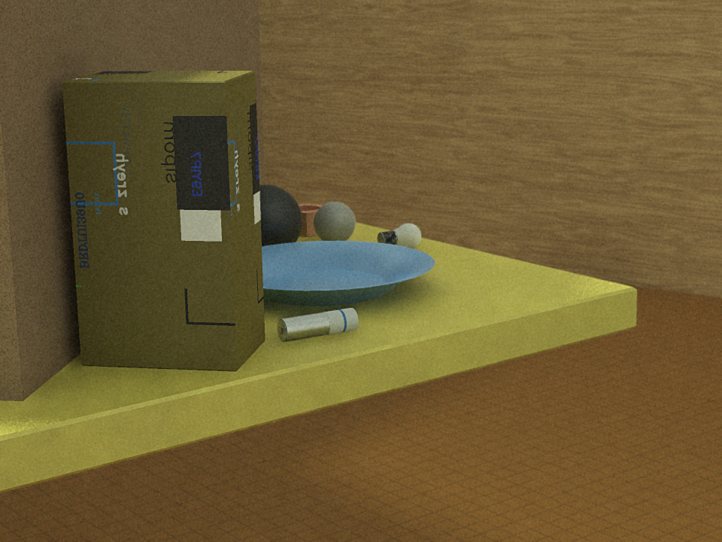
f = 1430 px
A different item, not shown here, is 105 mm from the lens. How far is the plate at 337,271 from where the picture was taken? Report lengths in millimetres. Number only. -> 1043
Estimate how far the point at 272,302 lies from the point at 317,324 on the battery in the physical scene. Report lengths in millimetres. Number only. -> 101
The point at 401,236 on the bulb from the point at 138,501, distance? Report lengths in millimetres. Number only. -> 1971
